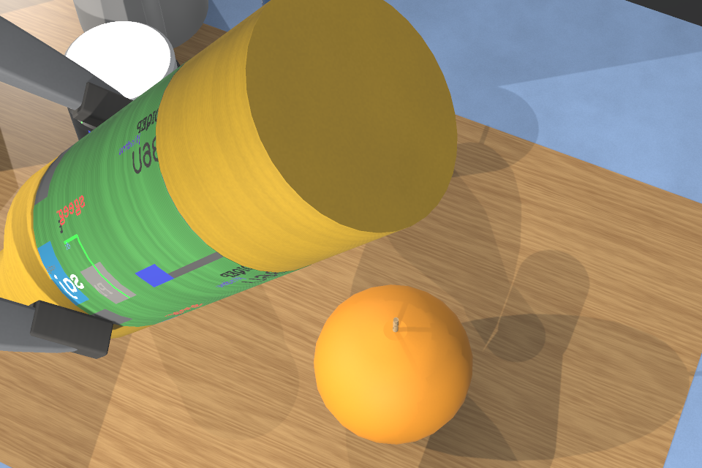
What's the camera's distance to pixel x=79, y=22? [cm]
~72.1 cm
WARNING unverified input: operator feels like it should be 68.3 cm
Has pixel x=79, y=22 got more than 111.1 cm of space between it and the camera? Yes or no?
no
